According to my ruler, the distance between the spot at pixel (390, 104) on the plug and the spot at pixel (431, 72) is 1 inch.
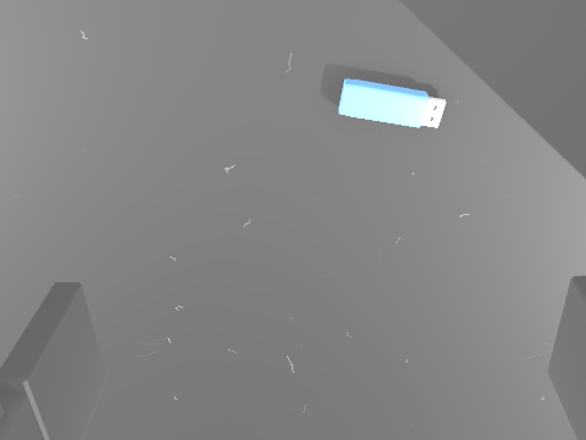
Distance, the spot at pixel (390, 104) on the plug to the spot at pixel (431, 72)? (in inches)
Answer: 1 inch
